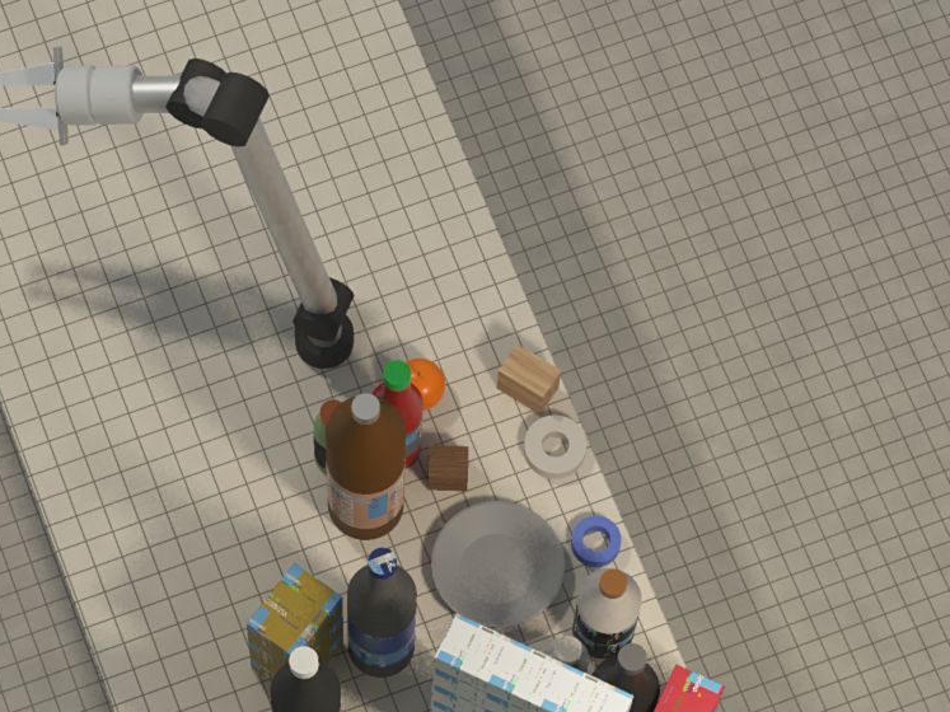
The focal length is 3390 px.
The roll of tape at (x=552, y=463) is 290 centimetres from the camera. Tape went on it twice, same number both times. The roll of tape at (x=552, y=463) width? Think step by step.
Distance from the camera = 290.0 cm, as given
Edge pixels: (524, 447), (585, 447)
Span in the image = 585 - 524 = 61 px
Physical span = distance from the camera * span in the image / focal length = 290.0 * 61 / 3390 = 5.2 cm
